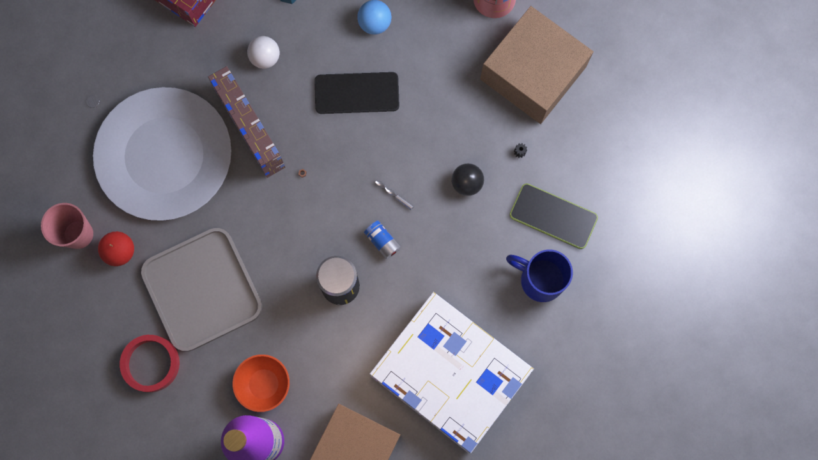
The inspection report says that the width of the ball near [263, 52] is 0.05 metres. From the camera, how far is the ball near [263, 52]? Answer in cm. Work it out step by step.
Physical size ≈ 5.0 cm (given)
Opposite edges: (247, 52), (278, 52)
Size in the image = 278 − 247 = 31 px
Focal length ≈ 1080 px
Distance = focal length × physical size ÷ size in the image = 1080 × 5.0 ÷ 31 = 174.2 cm
